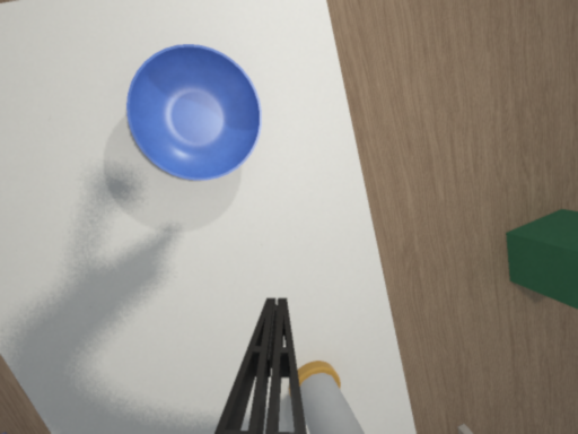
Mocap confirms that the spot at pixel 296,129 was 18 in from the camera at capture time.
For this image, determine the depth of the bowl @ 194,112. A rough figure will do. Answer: roughly 16 in
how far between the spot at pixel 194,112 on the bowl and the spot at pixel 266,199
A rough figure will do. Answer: roughly 6 in
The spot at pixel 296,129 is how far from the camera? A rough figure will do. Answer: 18 in
